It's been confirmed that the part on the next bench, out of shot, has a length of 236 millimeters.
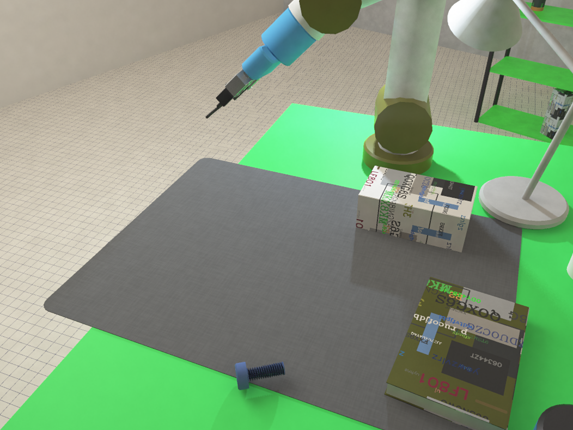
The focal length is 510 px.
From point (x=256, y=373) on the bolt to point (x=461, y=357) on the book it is 243 millimeters.
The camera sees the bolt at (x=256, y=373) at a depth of 593 millimeters.
